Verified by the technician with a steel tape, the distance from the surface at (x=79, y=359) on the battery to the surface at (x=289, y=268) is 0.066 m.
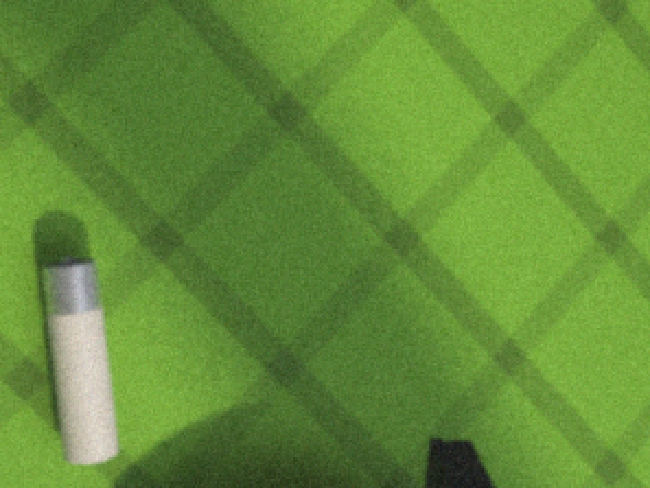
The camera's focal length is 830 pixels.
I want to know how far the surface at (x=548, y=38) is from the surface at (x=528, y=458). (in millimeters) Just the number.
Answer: 128
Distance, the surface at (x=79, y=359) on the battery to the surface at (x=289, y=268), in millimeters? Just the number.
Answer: 66
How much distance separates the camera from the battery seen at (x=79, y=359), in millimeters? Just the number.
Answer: 201
